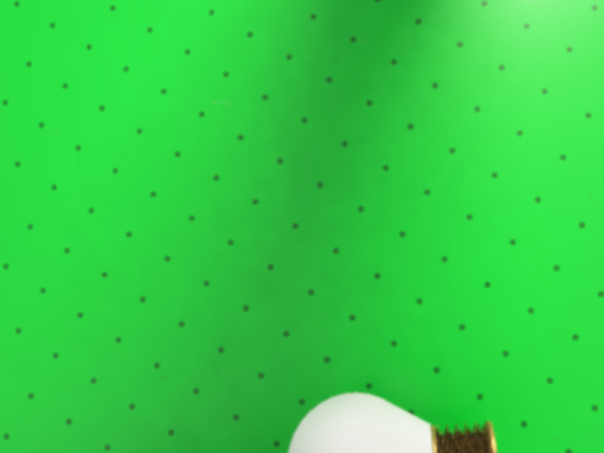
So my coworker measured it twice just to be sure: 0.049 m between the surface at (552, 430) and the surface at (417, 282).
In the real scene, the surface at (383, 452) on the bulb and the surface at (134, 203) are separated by 0.092 m, point to point.
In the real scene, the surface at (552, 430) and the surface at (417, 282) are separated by 0.049 m, point to point.
